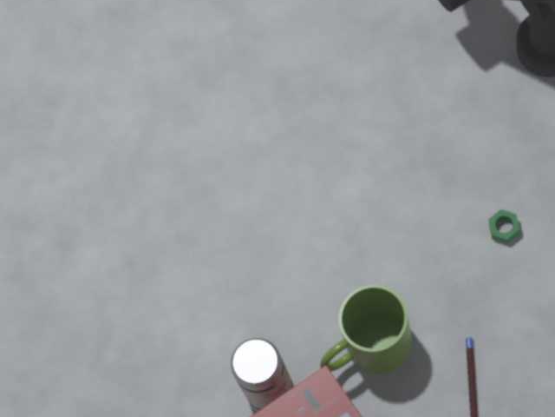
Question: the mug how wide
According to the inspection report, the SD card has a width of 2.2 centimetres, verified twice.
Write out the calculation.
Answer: Distance ≈ 204.3 cm
Edge pixels: (339, 322), (410, 349)
Apparent span = sqrt((410 - 339)^2 + (349 - 322)^2) = 76 px
Focal length ≈ 1880 px
Physical span = distance * apparent span / focal length = 204.3 * 76 / 1880 = 8.3 cm
